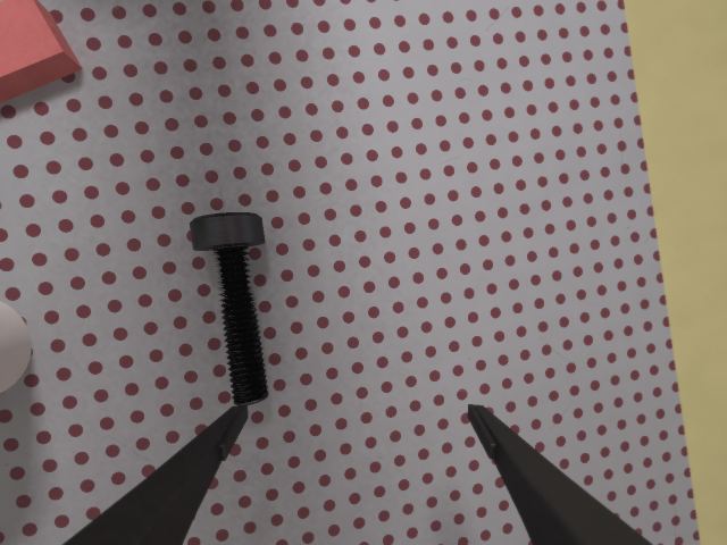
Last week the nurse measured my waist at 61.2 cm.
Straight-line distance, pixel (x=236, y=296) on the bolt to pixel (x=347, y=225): 8 cm.
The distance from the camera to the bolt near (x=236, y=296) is 19.6 cm.
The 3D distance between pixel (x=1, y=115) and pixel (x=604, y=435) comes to 43 cm.
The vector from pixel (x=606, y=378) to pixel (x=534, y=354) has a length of 6 cm.
